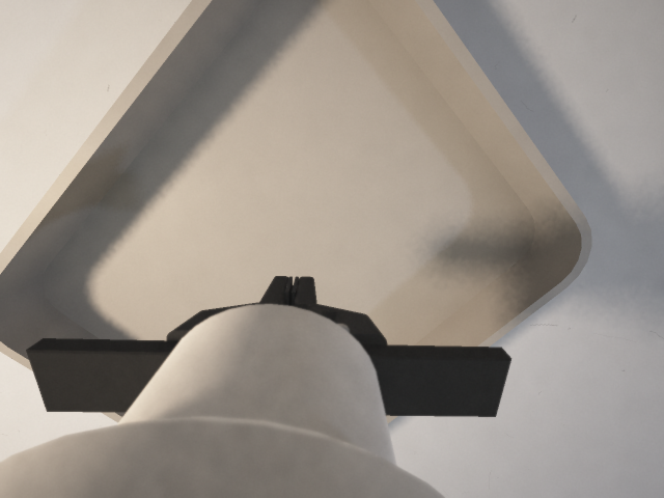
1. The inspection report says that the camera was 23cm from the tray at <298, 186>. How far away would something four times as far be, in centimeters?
92cm
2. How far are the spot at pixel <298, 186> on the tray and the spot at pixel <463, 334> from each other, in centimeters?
Roughly 17.8cm
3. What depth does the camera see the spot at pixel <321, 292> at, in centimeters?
Roughly 25.8cm
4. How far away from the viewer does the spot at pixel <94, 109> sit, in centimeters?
Roughly 21.1cm
